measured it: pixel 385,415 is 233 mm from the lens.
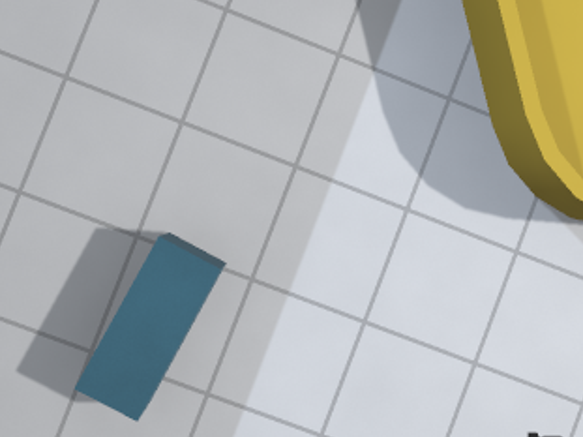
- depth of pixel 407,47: 227 mm
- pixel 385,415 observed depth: 233 mm
